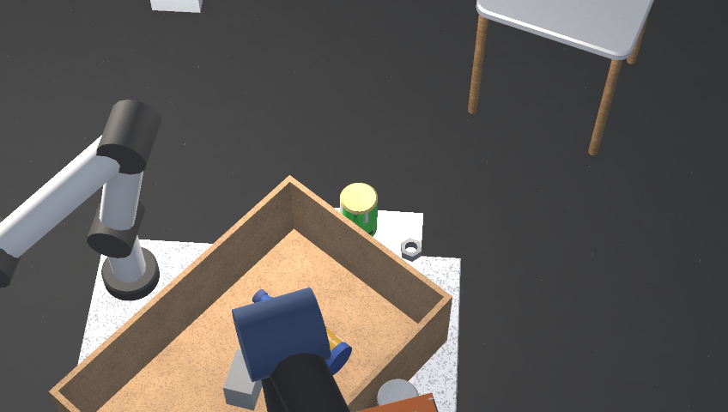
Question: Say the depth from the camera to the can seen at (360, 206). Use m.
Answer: 2.42

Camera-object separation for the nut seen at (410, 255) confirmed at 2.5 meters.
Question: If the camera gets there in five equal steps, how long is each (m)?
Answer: 0.5

